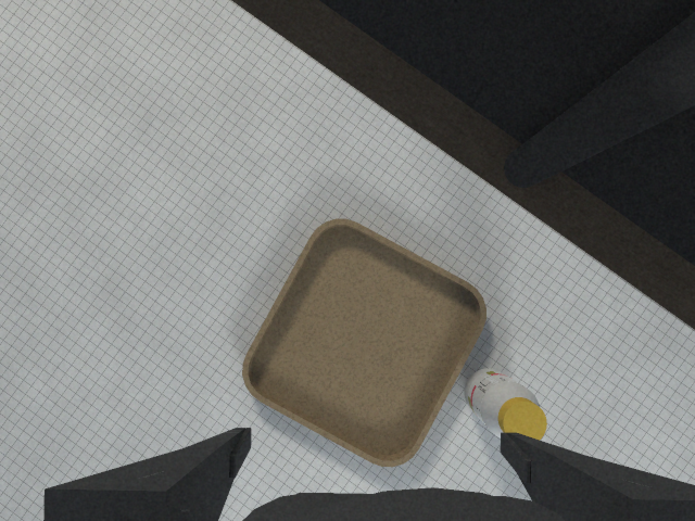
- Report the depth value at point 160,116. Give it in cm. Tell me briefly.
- About 46.2 centimetres.
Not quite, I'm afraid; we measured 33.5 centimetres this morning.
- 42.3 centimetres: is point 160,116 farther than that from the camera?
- no
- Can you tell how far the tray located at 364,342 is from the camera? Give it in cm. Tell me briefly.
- Depth: 32.8 centimetres.
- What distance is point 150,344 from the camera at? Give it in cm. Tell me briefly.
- 33.1 centimetres from the camera.
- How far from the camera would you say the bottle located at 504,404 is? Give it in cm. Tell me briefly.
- That's 26.8 centimetres.
